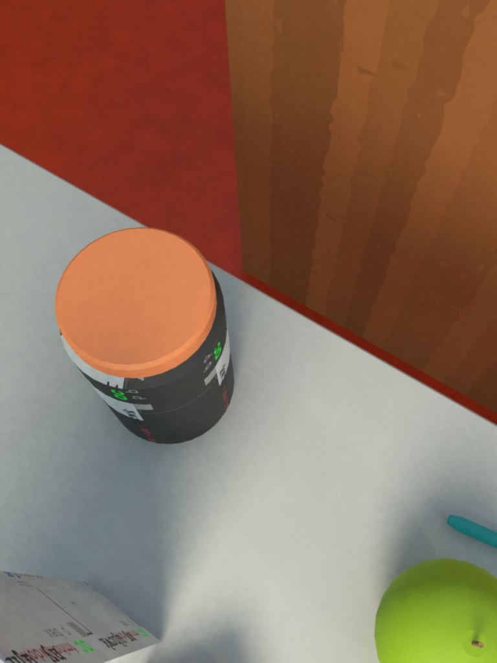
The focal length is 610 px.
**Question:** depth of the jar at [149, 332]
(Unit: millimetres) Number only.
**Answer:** 293

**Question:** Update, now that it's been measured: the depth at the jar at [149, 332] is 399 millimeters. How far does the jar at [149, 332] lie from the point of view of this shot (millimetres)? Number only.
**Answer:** 399

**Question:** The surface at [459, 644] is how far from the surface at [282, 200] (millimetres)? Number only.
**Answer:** 1113

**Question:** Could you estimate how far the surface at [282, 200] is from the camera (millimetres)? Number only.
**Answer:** 1390

